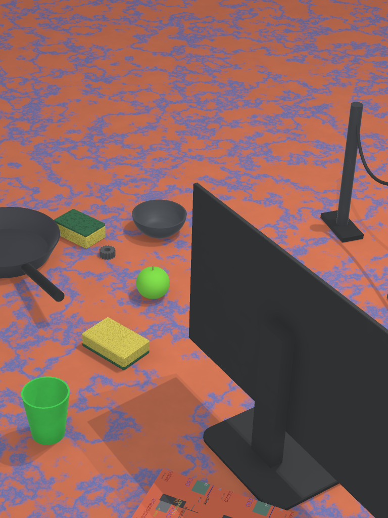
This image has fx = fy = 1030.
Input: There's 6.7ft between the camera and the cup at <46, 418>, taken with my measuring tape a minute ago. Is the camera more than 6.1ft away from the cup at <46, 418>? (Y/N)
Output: Y.
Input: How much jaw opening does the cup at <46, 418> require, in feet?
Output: ~0.3ft.
